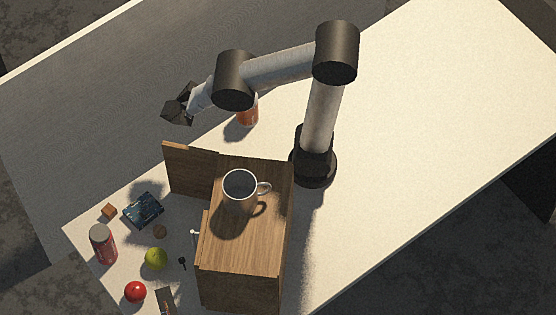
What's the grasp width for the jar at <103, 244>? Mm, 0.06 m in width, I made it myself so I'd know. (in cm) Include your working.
Physical size = 6.0 cm (your figure)
There's nothing to calculate: the width is 6.0 cm.
